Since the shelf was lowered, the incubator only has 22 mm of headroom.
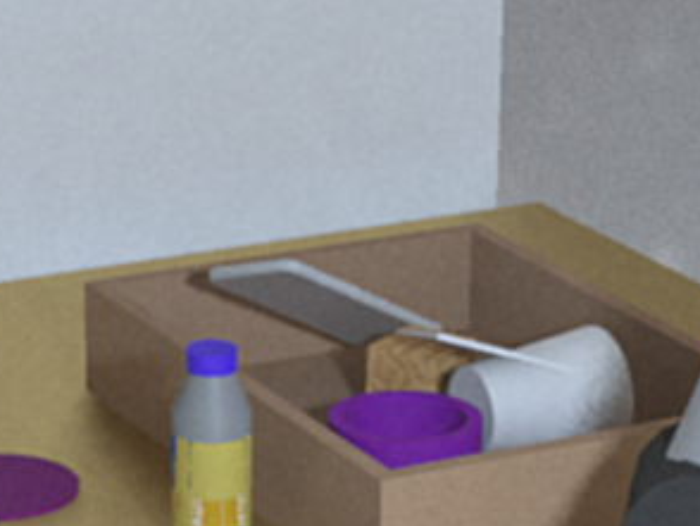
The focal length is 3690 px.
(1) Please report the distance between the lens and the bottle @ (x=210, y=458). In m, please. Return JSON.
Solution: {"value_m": 2.15}
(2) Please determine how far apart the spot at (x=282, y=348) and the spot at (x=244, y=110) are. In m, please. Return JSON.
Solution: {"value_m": 0.36}
